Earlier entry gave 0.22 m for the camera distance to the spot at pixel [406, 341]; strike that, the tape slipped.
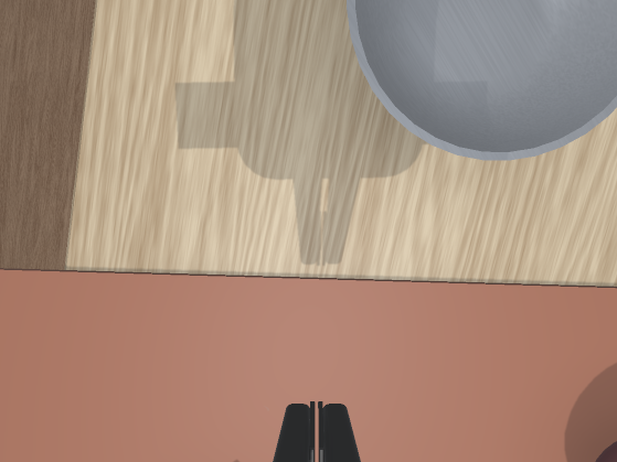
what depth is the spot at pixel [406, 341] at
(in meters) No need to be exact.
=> The distance between the lens and the spot at pixel [406, 341] is 0.18 m.
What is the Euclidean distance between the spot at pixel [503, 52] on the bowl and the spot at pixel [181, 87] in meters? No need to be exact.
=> A straight line from the spot at pixel [503, 52] on the bowl to the spot at pixel [181, 87] would be 0.13 m long.
